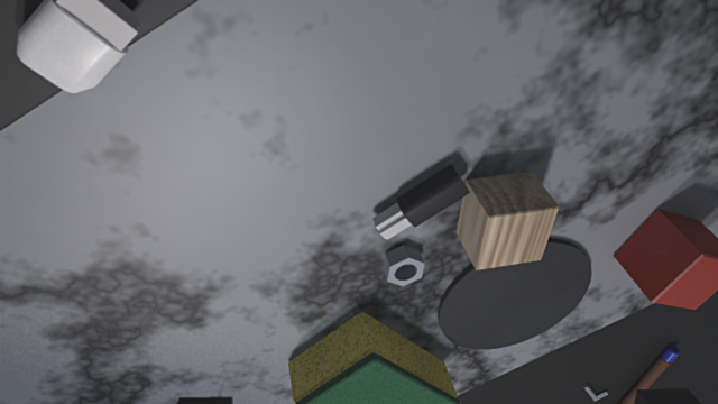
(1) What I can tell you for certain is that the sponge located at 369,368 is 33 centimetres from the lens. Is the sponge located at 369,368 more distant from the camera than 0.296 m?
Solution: yes
